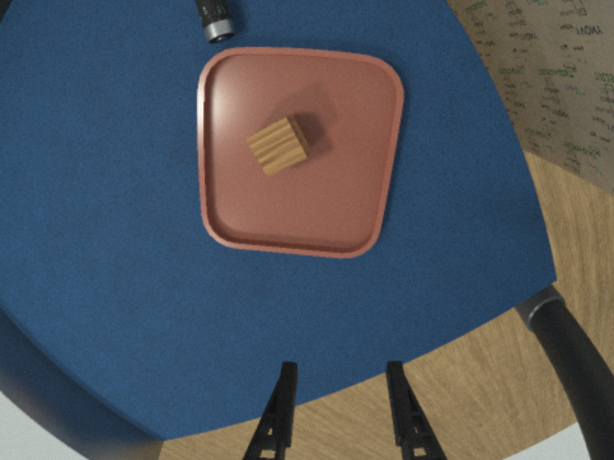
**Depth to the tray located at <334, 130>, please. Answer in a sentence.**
I'd estimate 13.4 inches.

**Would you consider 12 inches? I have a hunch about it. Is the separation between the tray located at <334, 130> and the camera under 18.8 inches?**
yes

